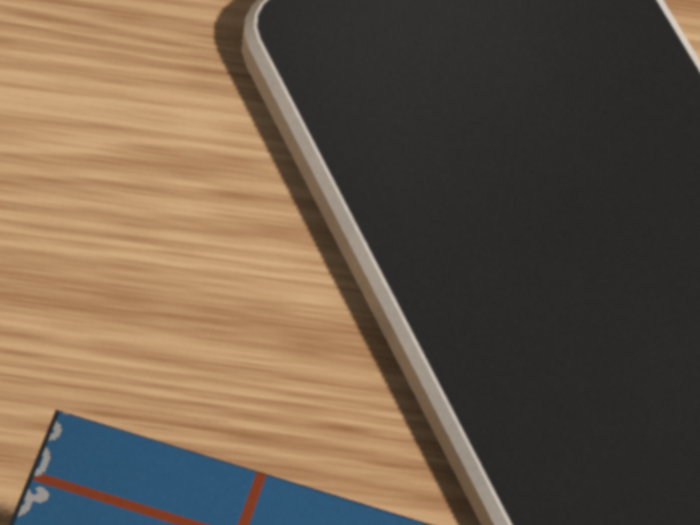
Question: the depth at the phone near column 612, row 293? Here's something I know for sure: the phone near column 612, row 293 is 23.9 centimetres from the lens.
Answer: 23.9 centimetres.

